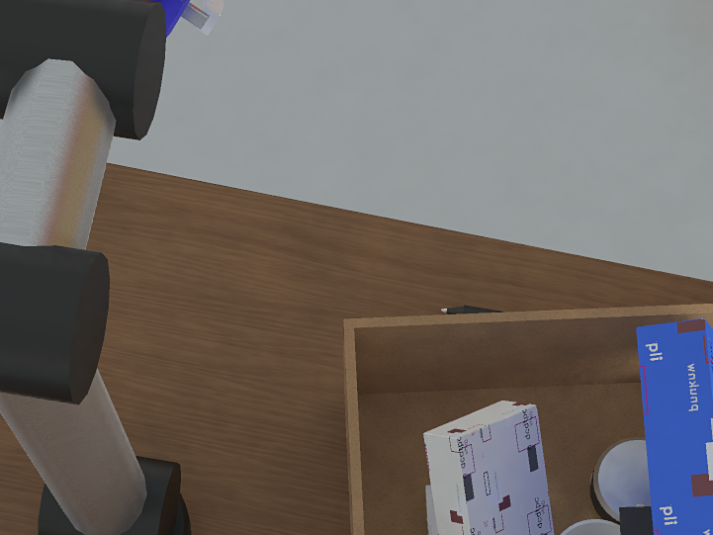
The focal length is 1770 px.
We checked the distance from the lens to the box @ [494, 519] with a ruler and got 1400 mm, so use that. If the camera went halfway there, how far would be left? 700 mm.
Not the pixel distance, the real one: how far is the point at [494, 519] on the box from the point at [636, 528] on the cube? Around 129 mm.
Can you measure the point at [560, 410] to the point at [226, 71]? Around 1114 mm.
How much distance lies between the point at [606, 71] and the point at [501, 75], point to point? Around 154 mm.
